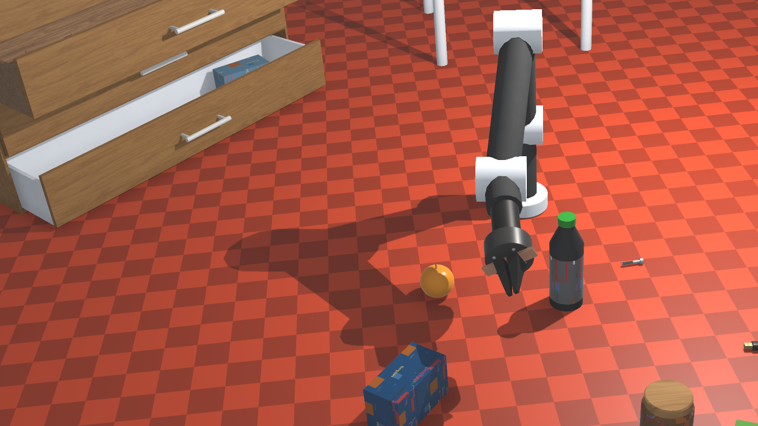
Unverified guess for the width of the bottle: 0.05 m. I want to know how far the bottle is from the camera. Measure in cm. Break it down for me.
Real span ≈ 5.6 cm
Edges: (549, 261), (583, 261)
Span in pixels = 583 − 549 = 34 px
Focal length ≈ 1010 px
Depth = focal length × real span ÷ span in pixels = 1010 × 5.6 ÷ 34 = 166.4 cm
